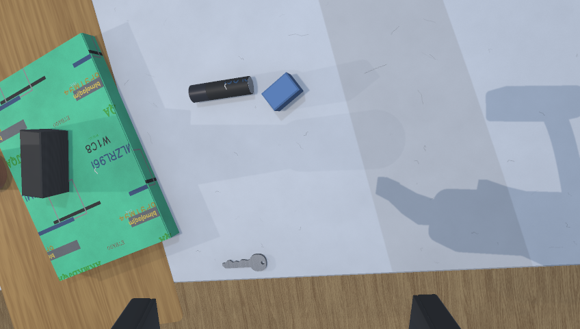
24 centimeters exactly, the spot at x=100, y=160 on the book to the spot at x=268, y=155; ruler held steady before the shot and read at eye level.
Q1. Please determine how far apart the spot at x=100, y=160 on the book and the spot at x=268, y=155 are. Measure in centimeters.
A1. 24 cm, going by the figure you gave.

